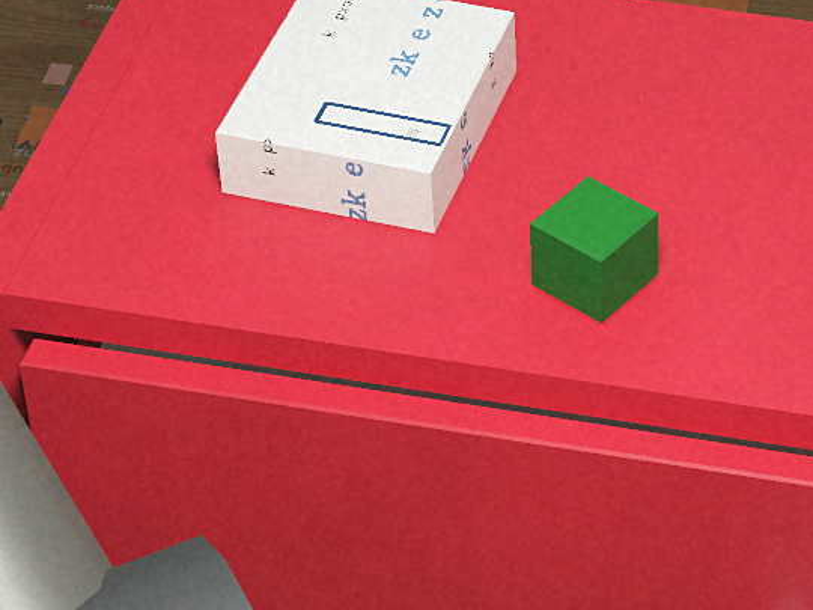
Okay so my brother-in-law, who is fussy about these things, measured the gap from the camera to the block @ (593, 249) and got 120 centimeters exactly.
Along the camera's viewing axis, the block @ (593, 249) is 120 centimeters out.
